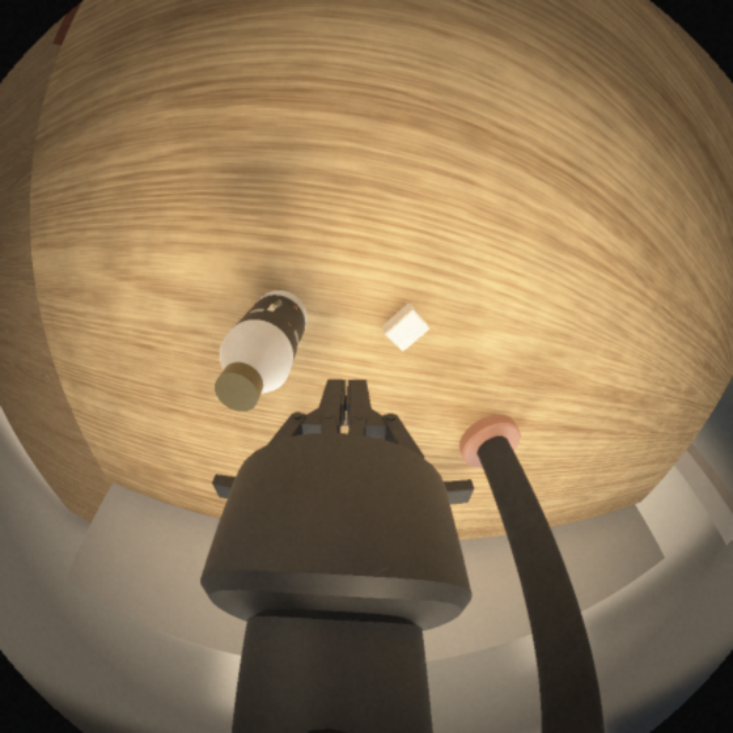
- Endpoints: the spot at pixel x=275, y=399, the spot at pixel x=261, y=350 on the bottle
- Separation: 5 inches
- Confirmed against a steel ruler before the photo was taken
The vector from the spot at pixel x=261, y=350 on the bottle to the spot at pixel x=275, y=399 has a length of 5 inches.
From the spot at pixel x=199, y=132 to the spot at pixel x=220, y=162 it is 1.4 inches.
